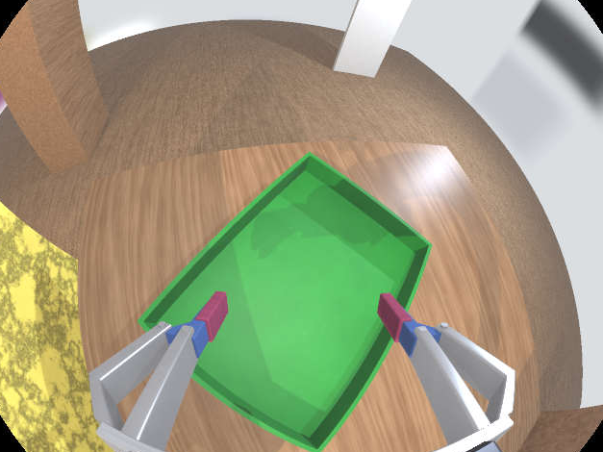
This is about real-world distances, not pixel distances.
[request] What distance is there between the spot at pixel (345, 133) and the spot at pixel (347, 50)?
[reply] Close to 1.175 metres.
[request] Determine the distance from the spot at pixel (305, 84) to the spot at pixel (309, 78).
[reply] 0.149 metres or so.
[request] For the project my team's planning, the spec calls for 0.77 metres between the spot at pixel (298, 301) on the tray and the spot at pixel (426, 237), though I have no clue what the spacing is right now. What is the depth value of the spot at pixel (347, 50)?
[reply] I'd estimate 1.689 metres.
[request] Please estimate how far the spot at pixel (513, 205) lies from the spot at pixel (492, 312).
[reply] It comes to 2.53 metres.
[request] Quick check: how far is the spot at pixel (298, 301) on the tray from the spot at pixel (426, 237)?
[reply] Looks like 0.21 metres.
